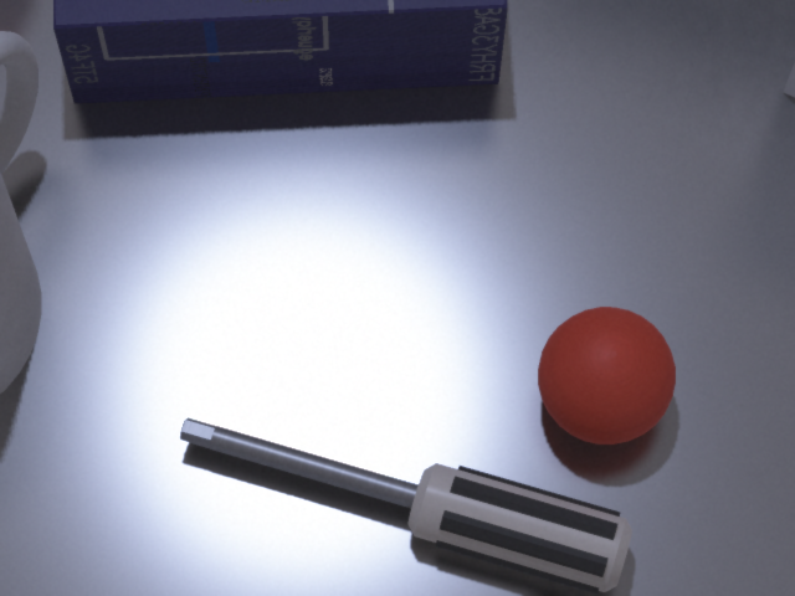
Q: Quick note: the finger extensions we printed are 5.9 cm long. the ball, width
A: 4.2 cm
